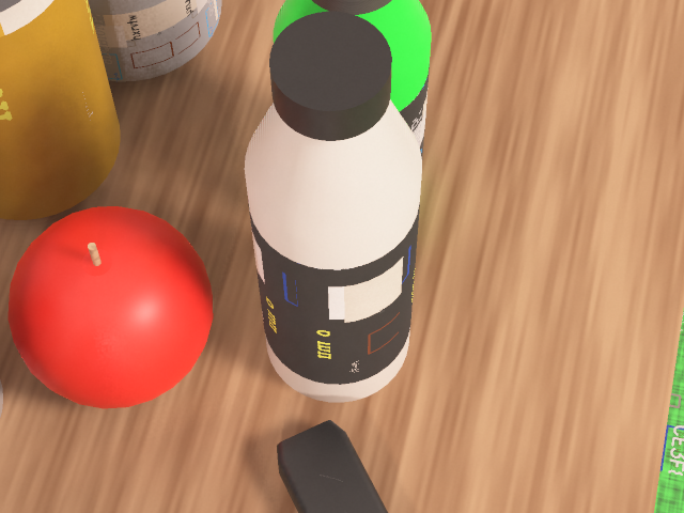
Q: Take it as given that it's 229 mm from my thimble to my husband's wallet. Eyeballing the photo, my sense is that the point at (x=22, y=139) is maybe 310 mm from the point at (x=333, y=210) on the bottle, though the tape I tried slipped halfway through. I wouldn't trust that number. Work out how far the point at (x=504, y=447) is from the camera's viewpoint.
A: Approximately 473 mm.
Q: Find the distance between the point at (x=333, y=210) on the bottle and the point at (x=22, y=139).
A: Approximately 136 mm.
